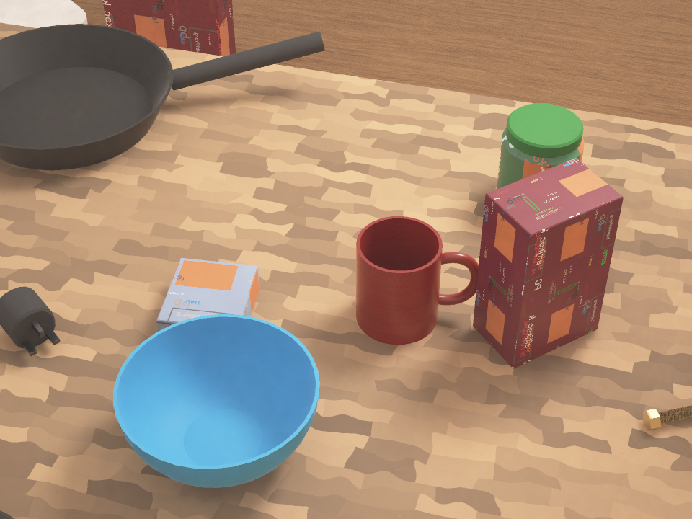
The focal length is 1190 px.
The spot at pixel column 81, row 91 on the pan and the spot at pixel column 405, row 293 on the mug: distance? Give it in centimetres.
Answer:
52.8 cm
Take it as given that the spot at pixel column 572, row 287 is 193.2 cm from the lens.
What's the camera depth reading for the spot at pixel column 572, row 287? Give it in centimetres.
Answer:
193.2 cm
